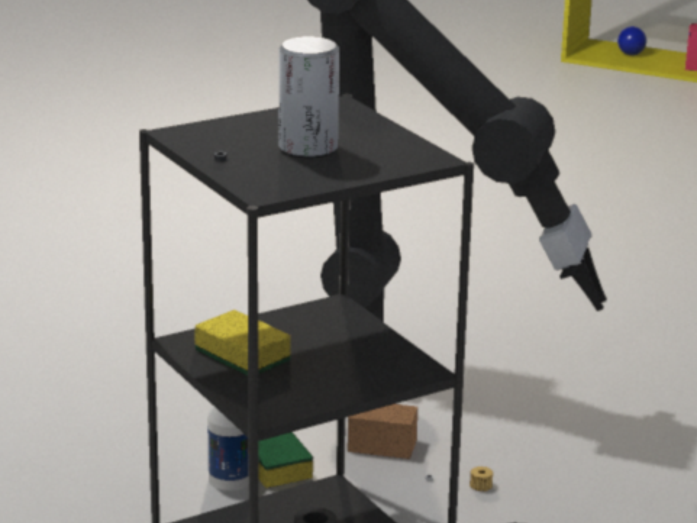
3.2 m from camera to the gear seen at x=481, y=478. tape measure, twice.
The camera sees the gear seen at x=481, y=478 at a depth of 3.2 m.
